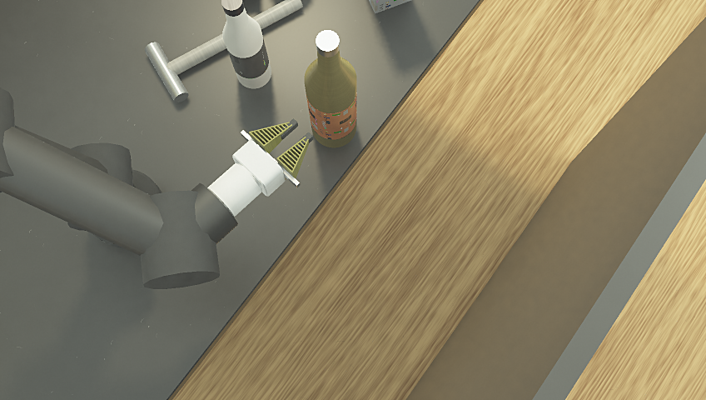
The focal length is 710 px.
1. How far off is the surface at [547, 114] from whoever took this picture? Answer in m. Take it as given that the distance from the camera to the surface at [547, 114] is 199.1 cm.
1.991
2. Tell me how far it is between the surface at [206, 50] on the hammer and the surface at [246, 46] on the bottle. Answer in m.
0.16
